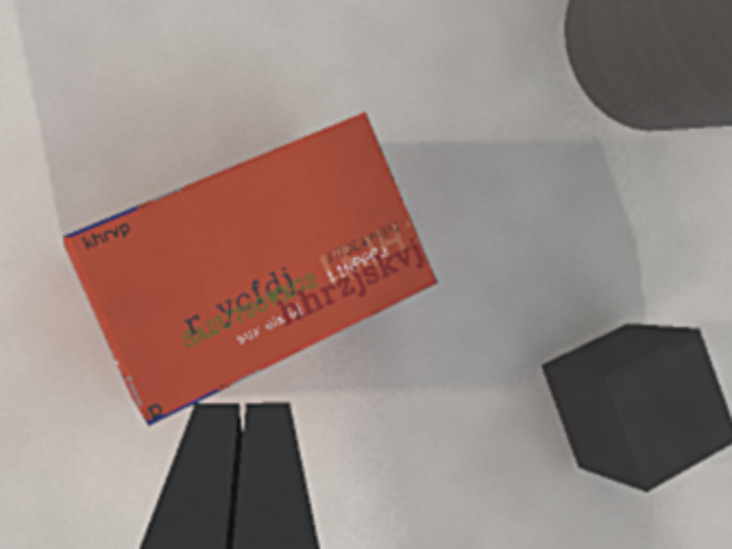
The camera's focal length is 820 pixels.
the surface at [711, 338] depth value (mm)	235
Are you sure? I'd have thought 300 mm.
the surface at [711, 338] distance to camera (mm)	235
